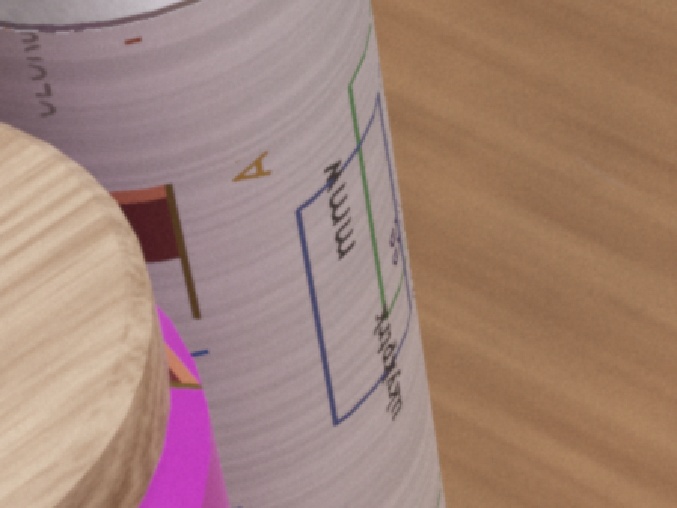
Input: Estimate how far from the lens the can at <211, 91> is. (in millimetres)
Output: 372
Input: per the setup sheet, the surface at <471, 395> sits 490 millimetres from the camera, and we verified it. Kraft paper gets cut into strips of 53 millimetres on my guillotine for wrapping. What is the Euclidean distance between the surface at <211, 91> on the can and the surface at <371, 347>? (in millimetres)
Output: 55
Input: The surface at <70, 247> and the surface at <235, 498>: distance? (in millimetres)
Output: 101
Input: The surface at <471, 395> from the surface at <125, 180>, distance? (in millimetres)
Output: 124
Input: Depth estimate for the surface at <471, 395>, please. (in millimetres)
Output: 490
